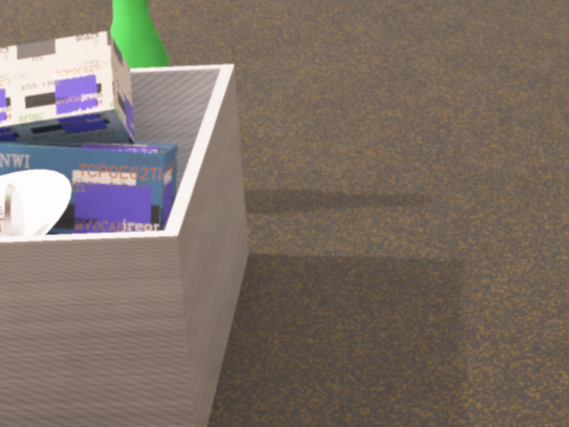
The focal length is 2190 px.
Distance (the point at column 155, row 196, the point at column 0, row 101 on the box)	0.5 feet
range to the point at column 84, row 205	5.6 feet
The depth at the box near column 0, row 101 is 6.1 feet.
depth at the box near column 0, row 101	6.1 feet
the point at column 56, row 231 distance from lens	6.1 feet
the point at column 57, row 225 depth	6.1 feet
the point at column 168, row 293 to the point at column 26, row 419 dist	0.5 feet
